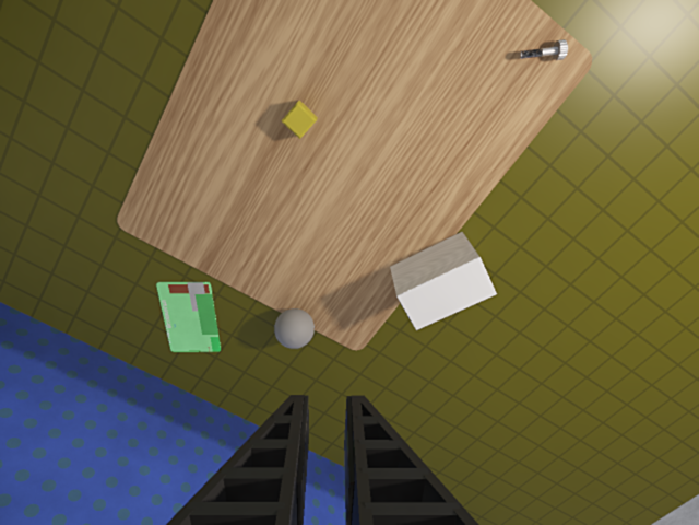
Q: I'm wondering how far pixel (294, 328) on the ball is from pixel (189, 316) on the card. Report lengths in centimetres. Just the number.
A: 12
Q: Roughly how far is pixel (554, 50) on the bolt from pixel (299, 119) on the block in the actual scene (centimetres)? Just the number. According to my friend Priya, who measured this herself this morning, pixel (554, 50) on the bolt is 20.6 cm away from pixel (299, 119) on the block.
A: 20.6
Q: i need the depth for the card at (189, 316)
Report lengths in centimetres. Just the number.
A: 44.5
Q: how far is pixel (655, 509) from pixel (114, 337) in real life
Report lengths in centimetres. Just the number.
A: 74.3
